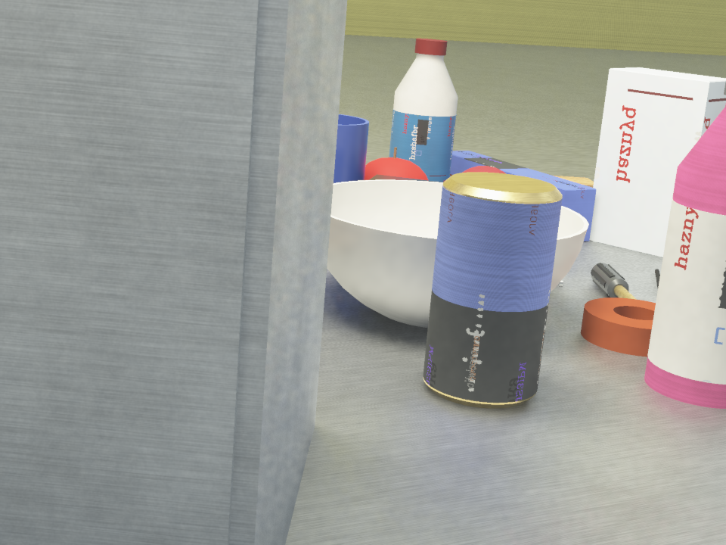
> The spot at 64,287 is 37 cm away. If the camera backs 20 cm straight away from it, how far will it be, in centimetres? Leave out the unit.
57
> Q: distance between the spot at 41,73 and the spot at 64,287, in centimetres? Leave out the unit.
7
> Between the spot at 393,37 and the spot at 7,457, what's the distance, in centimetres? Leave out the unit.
453.1
